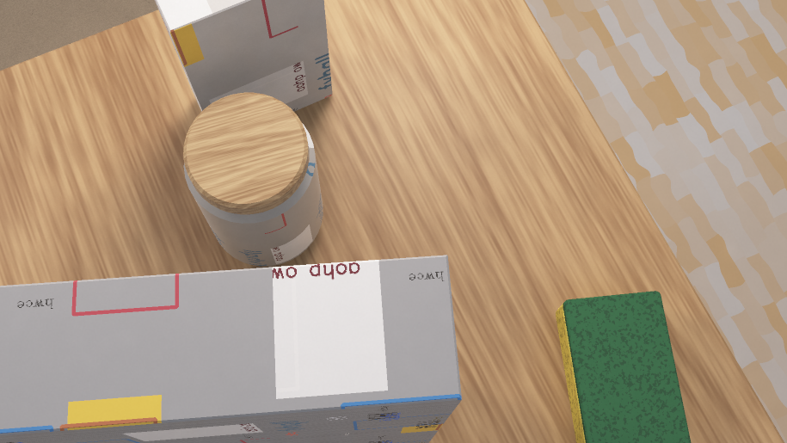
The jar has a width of 71 mm.
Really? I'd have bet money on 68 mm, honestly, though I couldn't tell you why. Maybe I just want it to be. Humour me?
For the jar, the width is 71 mm.
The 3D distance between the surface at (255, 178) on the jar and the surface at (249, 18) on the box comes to 88 mm.
